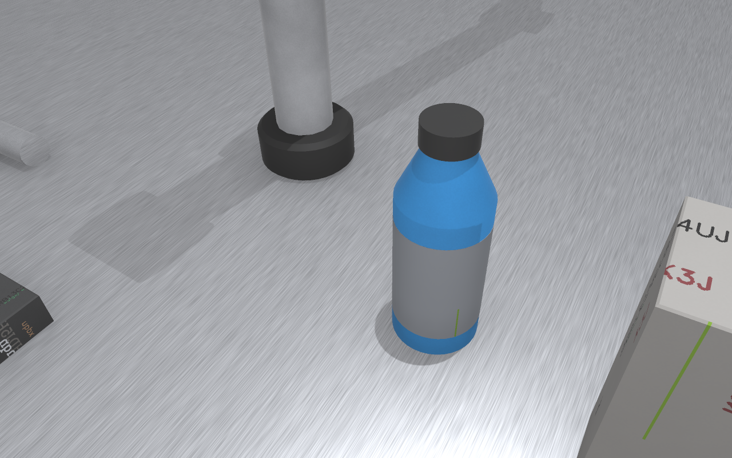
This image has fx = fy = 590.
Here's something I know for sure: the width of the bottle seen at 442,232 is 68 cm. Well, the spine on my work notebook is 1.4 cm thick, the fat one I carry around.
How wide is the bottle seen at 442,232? That 68 cm doesn't fit this picture. I'd estimate 5 cm.
